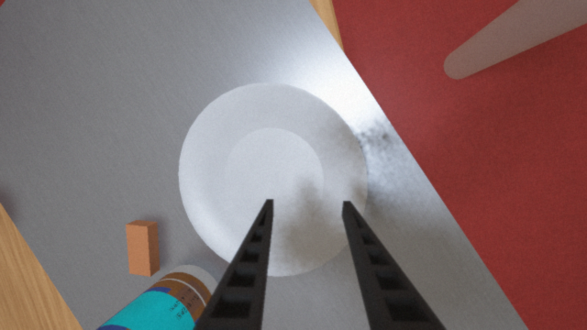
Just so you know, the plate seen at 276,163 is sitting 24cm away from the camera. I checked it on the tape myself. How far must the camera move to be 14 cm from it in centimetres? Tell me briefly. It works out to 10 cm.
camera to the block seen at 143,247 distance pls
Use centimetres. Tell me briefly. The distance from the camera to the block seen at 143,247 is 27.1 cm.
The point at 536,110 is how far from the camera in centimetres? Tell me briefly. The distance between the lens and the point at 536,110 is 83.2 cm.
